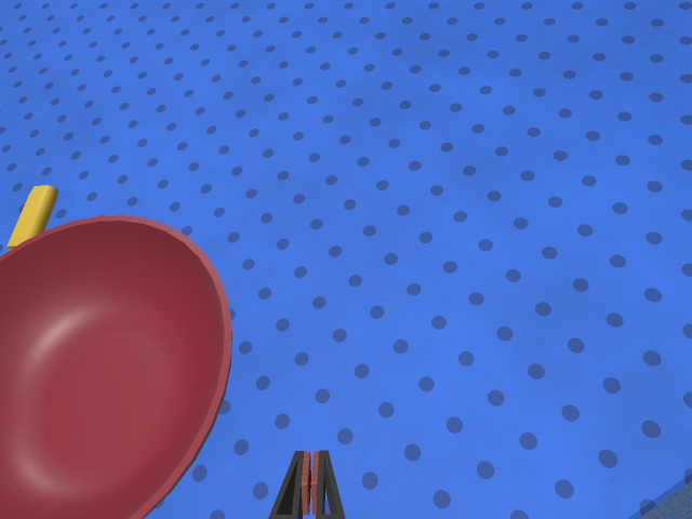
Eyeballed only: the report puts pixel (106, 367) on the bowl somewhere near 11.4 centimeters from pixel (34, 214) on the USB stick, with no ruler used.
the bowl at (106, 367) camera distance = 25.6 centimeters
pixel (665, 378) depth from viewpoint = 21 centimeters
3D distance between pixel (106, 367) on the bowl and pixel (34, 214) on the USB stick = 11 centimeters
